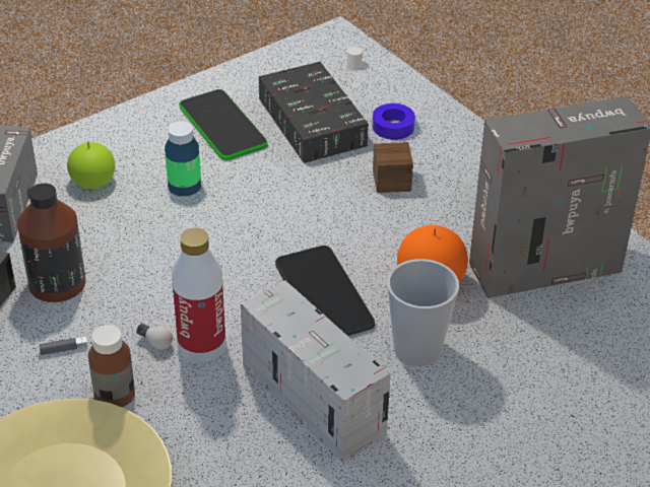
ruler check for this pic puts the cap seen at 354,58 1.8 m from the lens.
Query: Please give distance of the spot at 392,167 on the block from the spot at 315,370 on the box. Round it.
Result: about 0.4 m
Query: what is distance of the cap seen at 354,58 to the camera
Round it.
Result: 1.8 m
